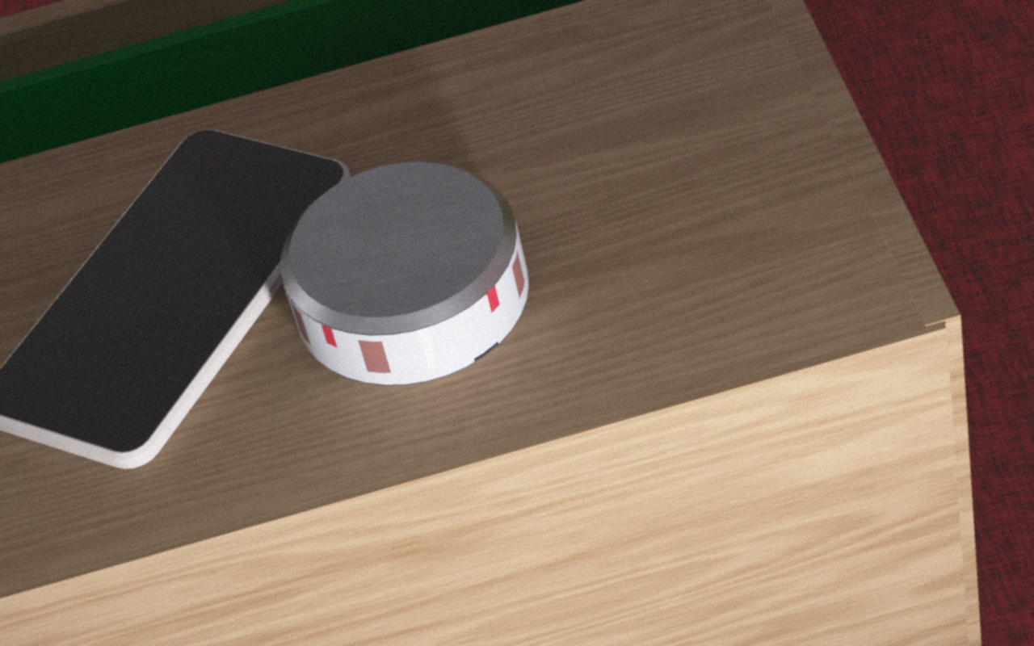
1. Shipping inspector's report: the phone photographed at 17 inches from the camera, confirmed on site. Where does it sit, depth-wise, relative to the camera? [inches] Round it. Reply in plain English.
The camera is separated from the phone by 17 inches.
